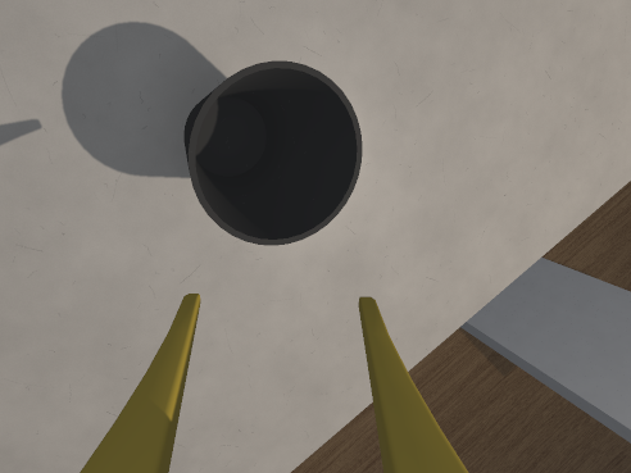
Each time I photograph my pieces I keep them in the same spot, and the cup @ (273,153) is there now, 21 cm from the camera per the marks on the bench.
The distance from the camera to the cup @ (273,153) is 21 cm.
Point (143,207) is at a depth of 20 cm.
